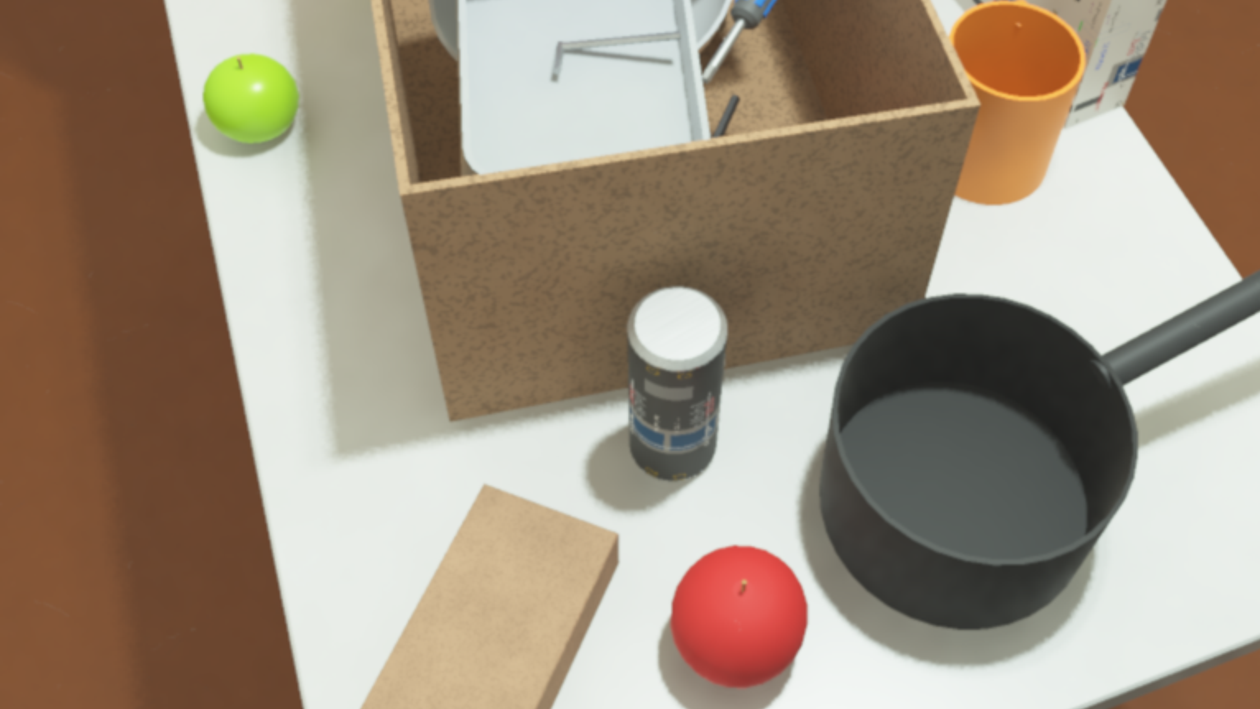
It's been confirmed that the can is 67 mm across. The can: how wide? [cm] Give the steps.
Physical size ≈ 6.7 cm (as stated)
There's nothing to calculate: the width is 6.7 cm.
